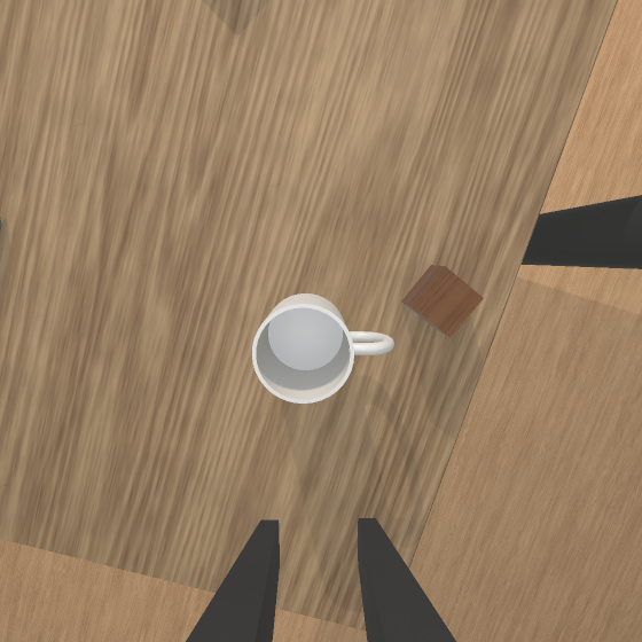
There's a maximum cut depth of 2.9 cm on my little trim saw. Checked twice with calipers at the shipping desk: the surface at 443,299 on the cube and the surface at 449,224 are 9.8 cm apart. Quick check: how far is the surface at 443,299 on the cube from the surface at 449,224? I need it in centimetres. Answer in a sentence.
Measured point to point, the surface at 443,299 on the cube and the surface at 449,224 are 9.8 cm apart.
